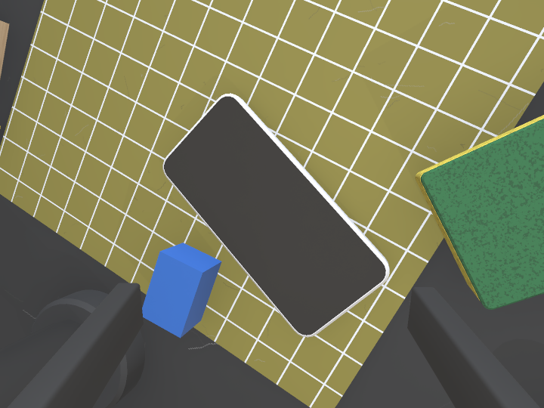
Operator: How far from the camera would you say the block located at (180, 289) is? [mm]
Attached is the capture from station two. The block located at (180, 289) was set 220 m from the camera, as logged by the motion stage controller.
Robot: About 222 millimetres, going by the photo. Is 220 m a typo?
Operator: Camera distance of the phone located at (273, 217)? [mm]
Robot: Approximately 220 millimetres
